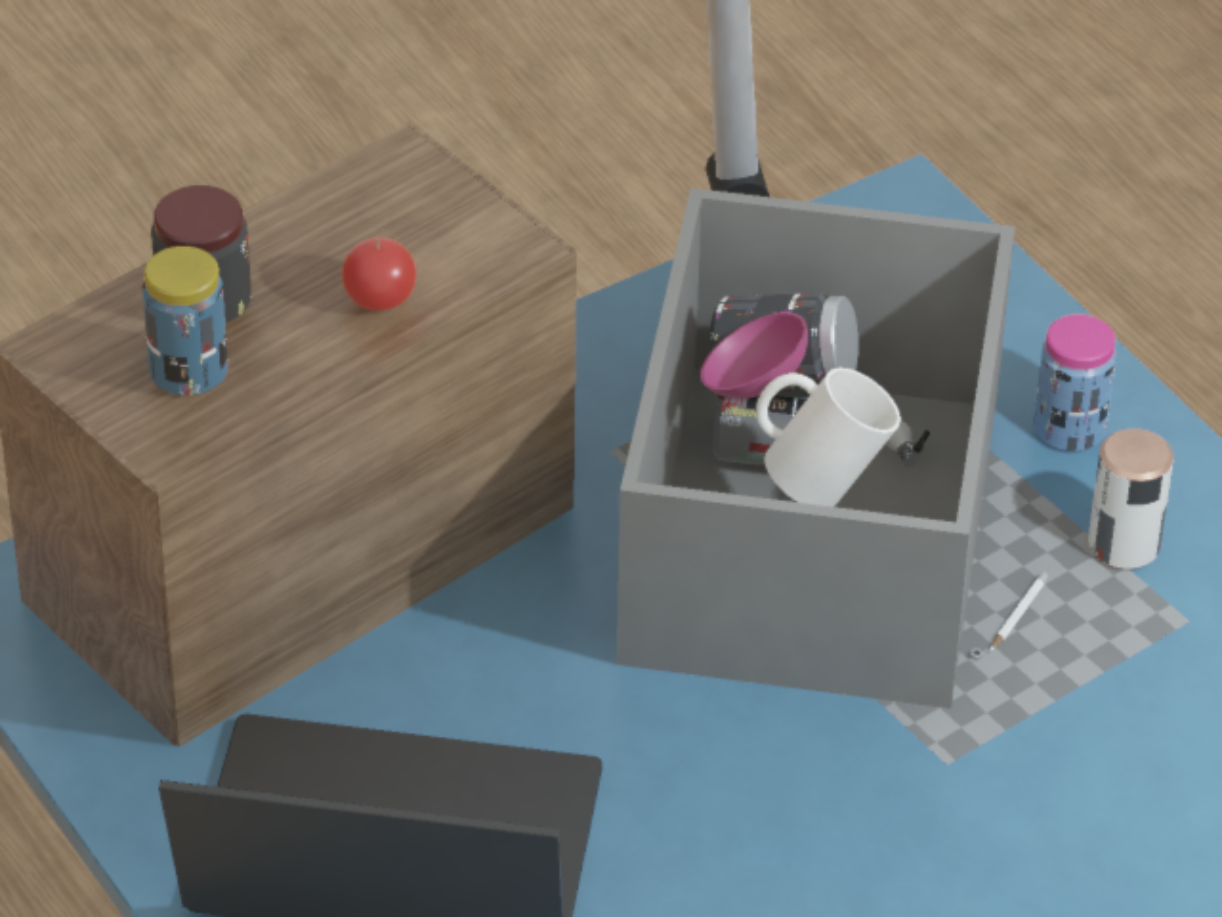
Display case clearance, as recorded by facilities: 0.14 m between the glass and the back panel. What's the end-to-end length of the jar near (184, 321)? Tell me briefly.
0.13 m, roughly.
